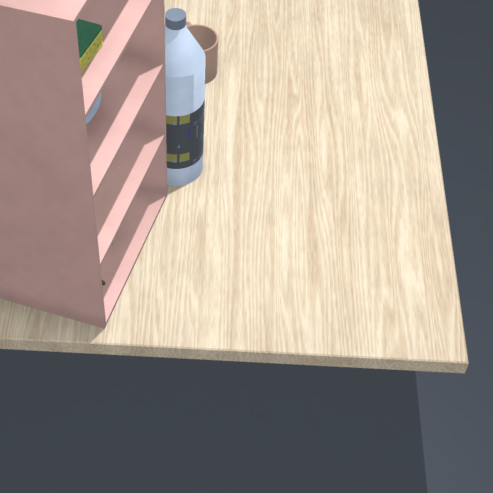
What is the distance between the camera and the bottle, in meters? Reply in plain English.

The z-distance from the camera to the bottle is 1.52m.

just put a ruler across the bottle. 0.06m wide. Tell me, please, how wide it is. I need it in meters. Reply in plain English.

The physical width of the bottle comes out to 0.06m.

